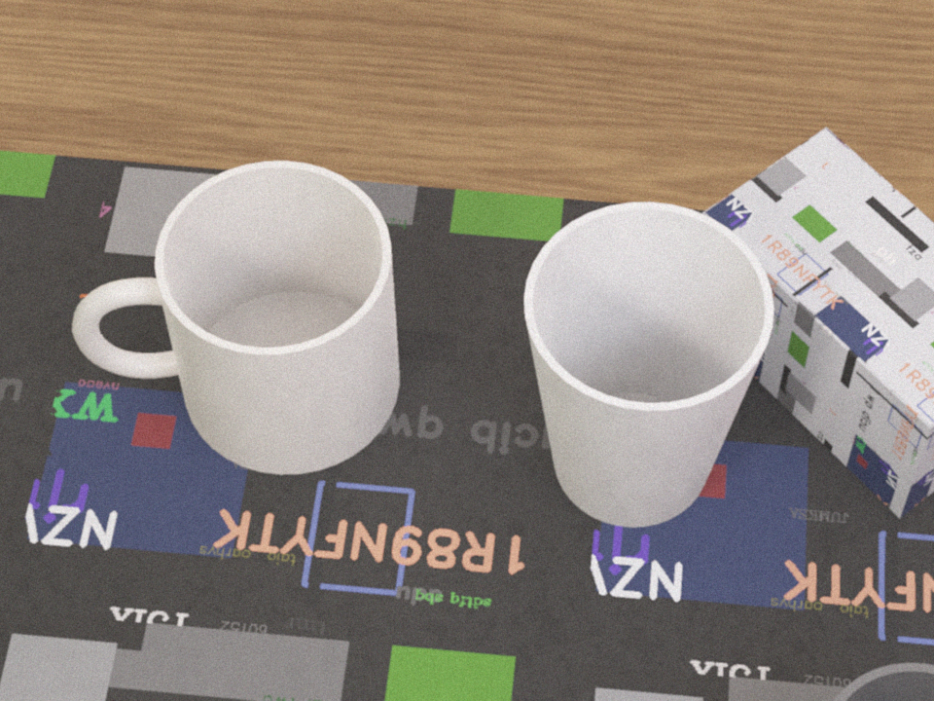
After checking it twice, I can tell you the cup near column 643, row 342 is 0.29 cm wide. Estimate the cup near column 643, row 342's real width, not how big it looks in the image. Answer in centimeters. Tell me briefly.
I think there's been a mix-up: it looks like 8.4 cm, not 0.29 cm.
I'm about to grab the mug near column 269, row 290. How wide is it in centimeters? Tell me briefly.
12.2 cm or so.
